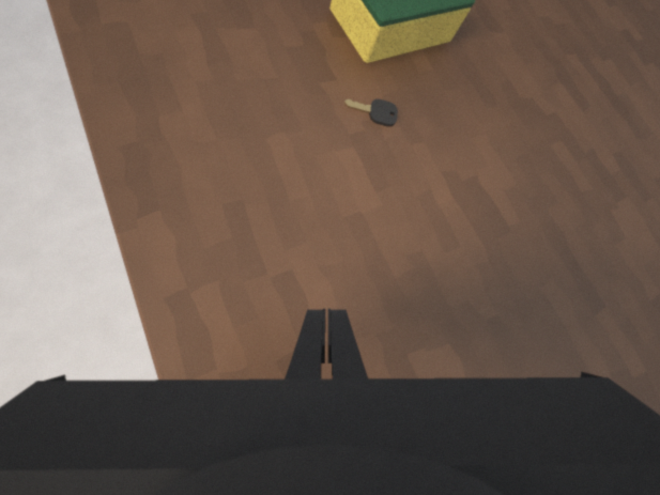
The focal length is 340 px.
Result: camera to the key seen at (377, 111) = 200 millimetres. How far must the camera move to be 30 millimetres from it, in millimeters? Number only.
170
